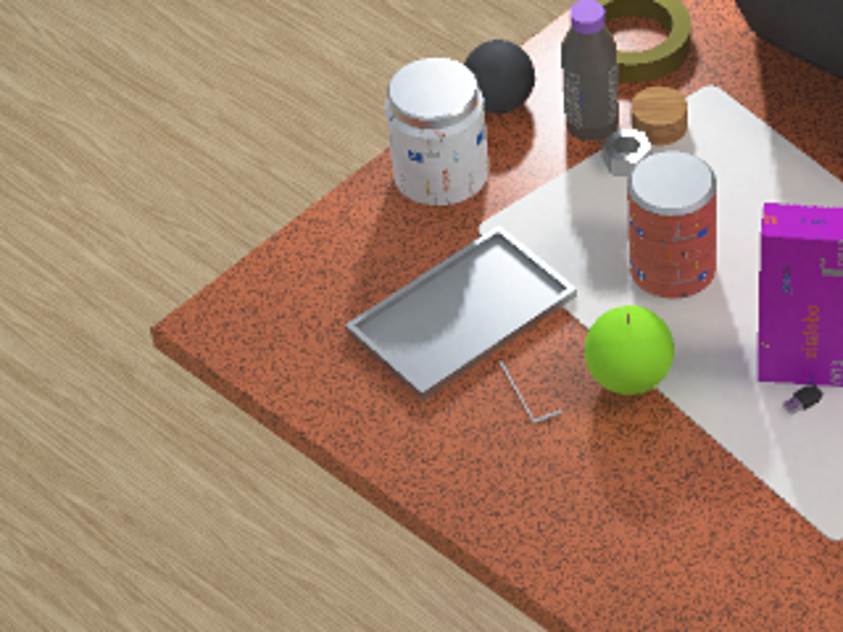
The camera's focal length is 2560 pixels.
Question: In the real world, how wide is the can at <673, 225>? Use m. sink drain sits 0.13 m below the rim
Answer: Around 0.07 m across.

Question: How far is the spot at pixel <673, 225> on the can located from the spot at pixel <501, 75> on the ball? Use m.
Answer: Looks like 0.27 m.

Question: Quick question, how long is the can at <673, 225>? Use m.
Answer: Estimated 0.12 m.

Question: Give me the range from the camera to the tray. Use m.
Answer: I'd say 2.15 m.

